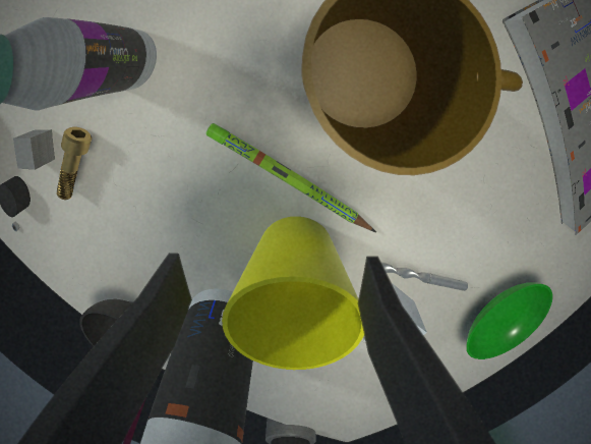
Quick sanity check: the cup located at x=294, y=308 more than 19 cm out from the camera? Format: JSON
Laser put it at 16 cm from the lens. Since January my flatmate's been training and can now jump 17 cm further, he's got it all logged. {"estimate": false}
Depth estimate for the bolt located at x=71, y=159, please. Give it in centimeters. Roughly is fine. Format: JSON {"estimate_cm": 13}
